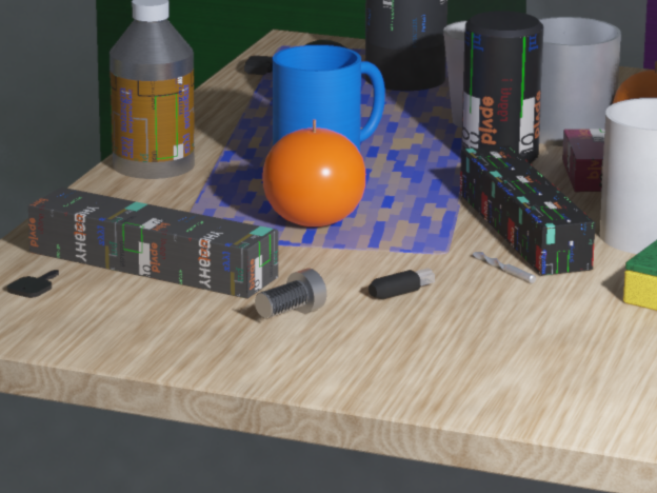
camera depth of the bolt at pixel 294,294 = 1.75 m
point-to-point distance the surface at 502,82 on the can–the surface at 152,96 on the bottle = 0.29 m
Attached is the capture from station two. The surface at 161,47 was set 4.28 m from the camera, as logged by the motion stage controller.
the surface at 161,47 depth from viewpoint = 4.28 m
